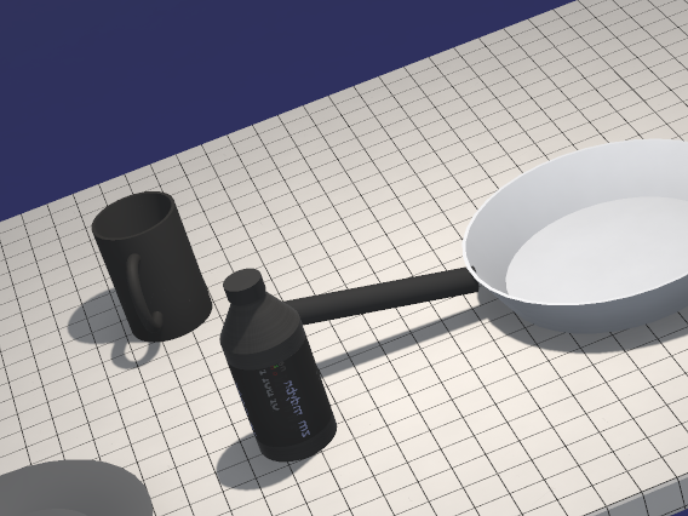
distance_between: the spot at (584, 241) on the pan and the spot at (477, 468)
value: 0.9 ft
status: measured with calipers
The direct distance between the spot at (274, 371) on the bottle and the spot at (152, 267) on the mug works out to 0.8 ft.
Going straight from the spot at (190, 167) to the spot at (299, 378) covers 1.7 ft.
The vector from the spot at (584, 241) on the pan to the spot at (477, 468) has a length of 0.9 ft.
